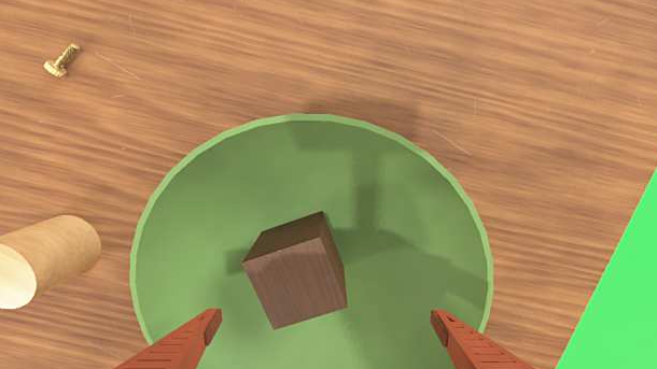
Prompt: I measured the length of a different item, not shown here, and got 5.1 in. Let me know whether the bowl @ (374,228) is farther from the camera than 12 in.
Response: no

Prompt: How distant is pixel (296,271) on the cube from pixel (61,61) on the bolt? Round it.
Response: roughly 7 in

